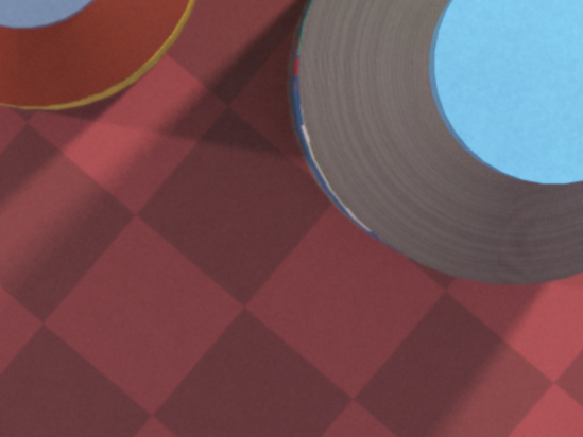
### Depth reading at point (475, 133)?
approximately 0.688 m

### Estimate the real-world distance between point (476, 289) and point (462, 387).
approximately 0.017 m

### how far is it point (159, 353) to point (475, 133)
approximately 0.239 m

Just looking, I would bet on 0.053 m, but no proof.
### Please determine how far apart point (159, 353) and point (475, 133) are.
approximately 0.239 m

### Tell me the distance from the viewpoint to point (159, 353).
approximately 0.92 m

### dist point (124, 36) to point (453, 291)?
approximately 0.113 m

